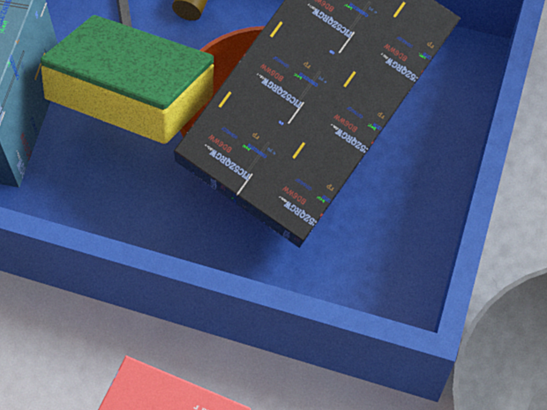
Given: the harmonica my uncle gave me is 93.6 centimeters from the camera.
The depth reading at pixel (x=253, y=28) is 78.1 centimeters.
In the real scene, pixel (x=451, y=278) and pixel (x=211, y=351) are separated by 16.2 centimeters, point to point.
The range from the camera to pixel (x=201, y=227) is 75.4 centimeters.
